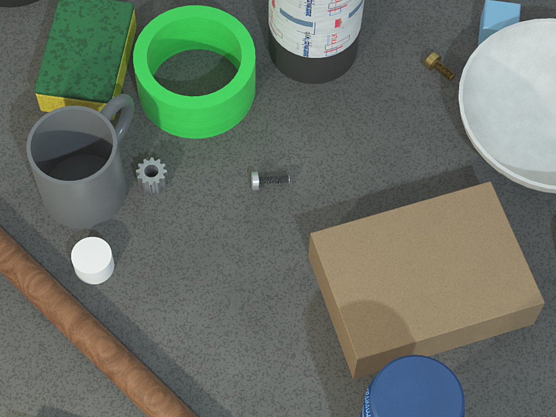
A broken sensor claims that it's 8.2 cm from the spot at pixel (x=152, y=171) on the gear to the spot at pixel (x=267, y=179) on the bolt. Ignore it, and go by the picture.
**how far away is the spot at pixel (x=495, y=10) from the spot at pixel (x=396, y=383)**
39.8 cm

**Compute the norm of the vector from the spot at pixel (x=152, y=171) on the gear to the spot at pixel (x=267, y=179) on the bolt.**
9.2 cm

